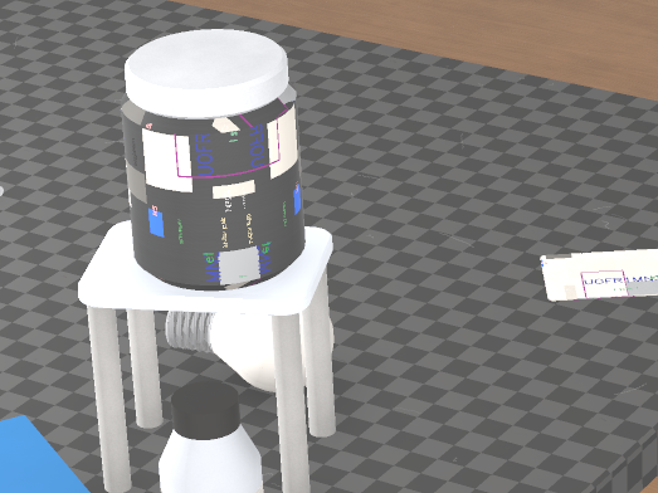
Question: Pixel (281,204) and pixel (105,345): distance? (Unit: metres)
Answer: approx. 0.11 m

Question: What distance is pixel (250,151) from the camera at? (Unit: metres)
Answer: approx. 1.44 m

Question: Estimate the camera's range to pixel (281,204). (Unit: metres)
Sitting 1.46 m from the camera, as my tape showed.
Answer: 1.46 m

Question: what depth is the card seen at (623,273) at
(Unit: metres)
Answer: approx. 1.7 m

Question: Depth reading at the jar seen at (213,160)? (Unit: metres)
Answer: approx. 1.43 m

